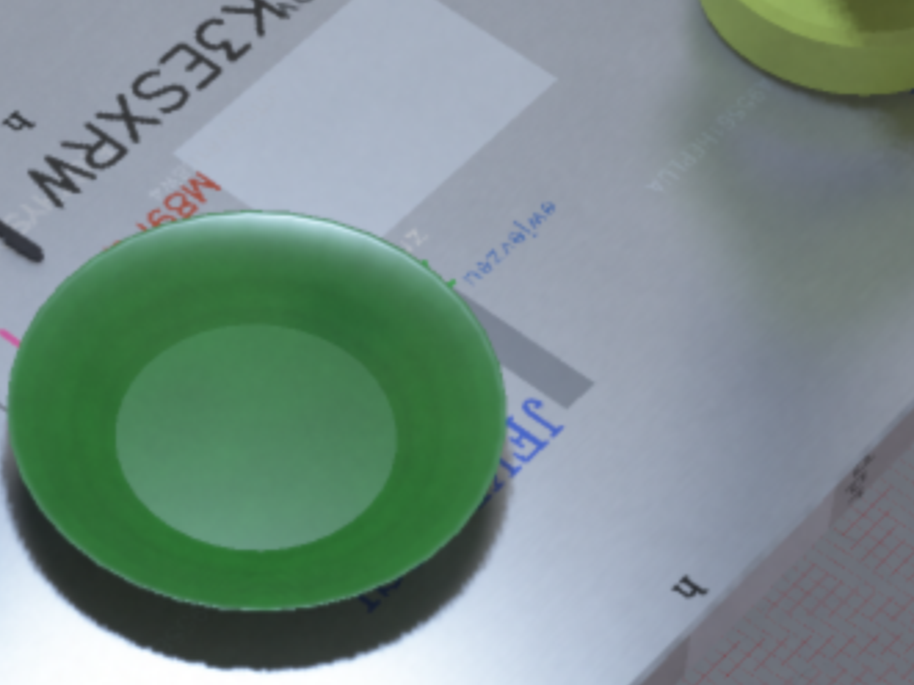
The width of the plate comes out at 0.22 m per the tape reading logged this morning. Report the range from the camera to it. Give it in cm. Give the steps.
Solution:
Physical size ≈ 22.0 cm, as given
Endpoints: (6, 410), (506, 410)
Size in the image = 506 − 6 = 500 px
Focal length ≈ 5020 px
Depth = focal length × physical size ÷ size in the image = 5020 × 22.0 ÷ 500 = 220.9 cm
